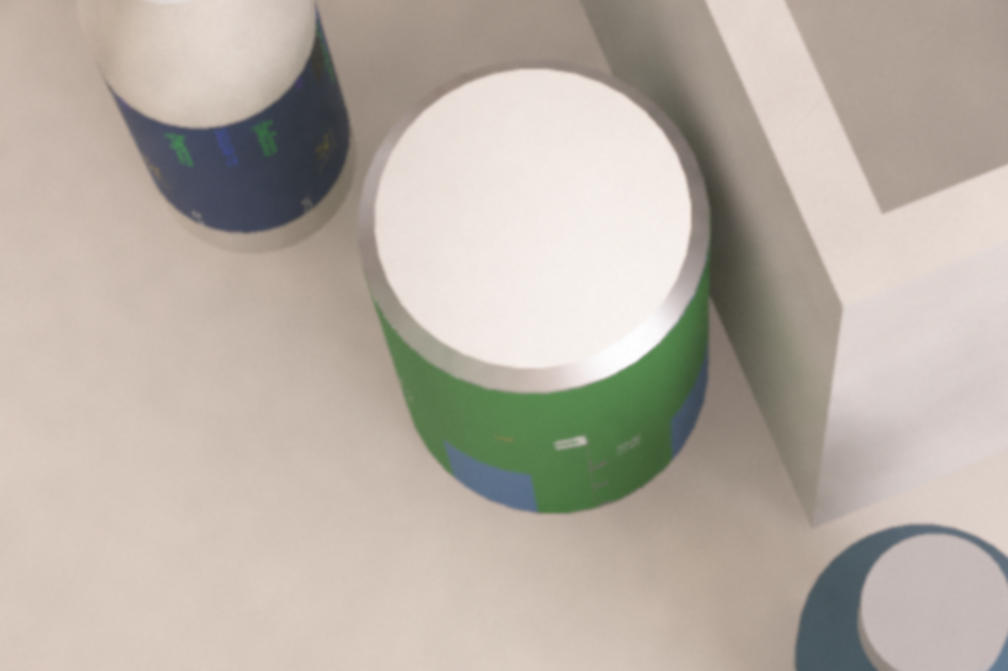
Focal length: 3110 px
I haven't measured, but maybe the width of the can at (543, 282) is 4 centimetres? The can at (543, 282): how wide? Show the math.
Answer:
Distance from the camera ≈ 65.2 cm
Endpoints: (368, 286), (709, 286)
Size in the image = 709 − 368 = 341 px
Actual size = distance from the camera × size in the image ÷ focal length = 65.2 × 341 ÷ 3110 = 7.1 cm
